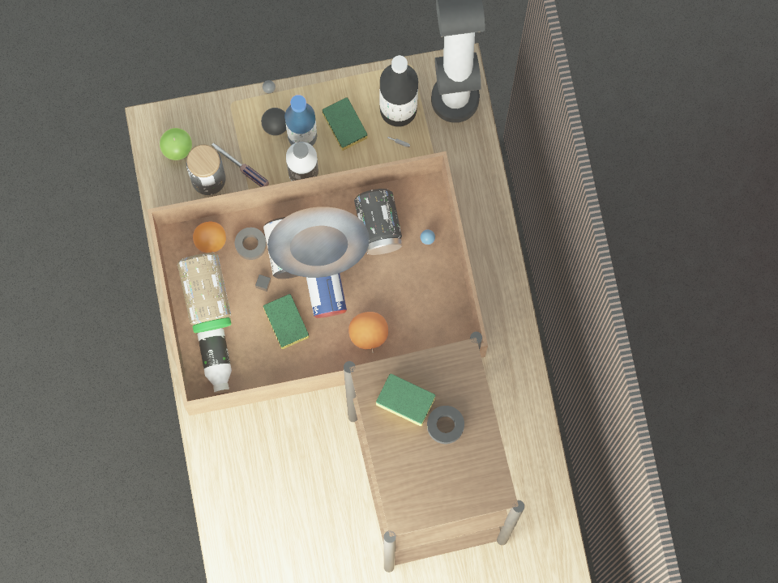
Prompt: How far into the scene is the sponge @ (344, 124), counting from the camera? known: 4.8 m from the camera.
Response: 4.8 m

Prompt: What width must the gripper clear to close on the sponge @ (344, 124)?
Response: around 0.06 m

